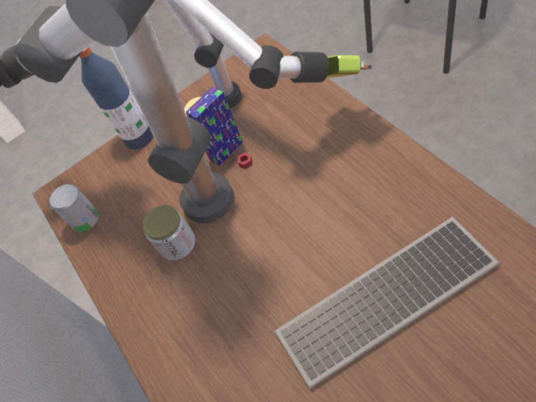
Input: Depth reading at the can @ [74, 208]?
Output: 1.21 m
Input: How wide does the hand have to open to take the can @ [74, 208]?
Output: 0.07 m
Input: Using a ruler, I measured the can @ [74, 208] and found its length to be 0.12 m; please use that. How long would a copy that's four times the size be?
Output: 0.48 m
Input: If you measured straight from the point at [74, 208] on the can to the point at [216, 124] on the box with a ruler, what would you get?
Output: 0.37 m
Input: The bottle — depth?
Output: 1.21 m
